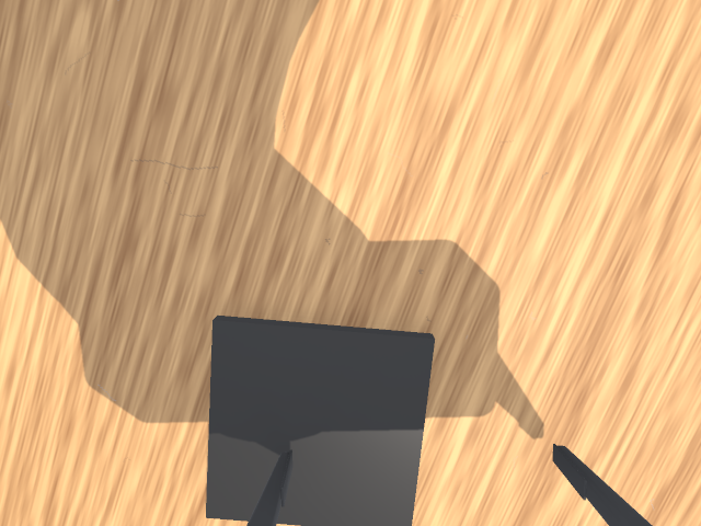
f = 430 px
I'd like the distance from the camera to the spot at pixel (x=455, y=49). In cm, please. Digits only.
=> 11.2
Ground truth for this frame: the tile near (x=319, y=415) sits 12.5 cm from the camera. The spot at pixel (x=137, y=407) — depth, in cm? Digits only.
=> 13
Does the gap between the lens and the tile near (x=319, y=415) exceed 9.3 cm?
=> yep
